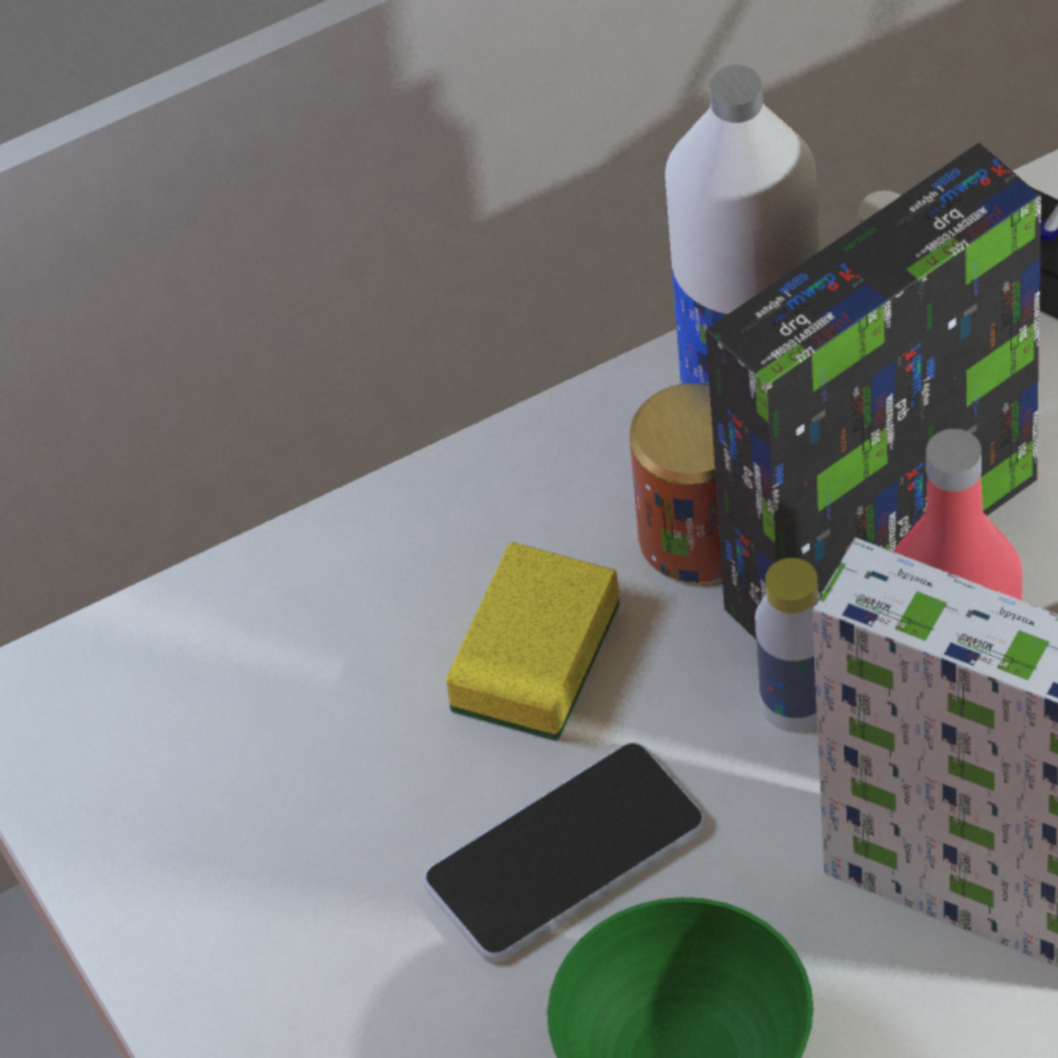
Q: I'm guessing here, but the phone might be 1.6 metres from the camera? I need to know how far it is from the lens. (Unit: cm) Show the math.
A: Real size: about 15.8 cm
Edges: (452, 922), (675, 779)
Apparent size = sqrt((675 - 452)^2 + (922 - 779)^2) = 265 px
Focal length: about 5450 px
Depth = focal length * real size / apparent size = 5450 * 15.8 / 265 = 324.9 cm
